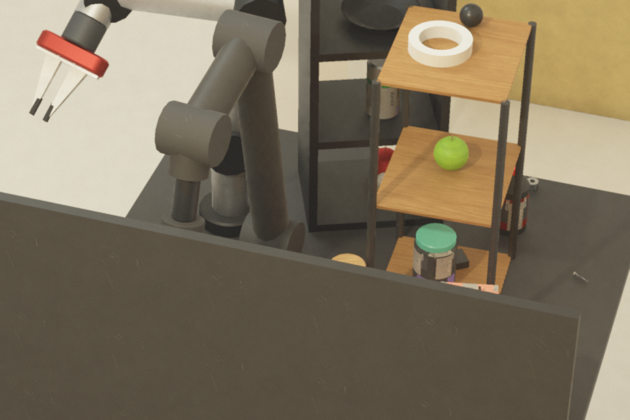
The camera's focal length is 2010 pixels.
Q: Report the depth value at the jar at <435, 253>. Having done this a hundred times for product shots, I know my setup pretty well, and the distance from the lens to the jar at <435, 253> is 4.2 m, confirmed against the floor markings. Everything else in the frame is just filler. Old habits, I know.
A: 4.2 m
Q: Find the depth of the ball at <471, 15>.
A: 3.96 m
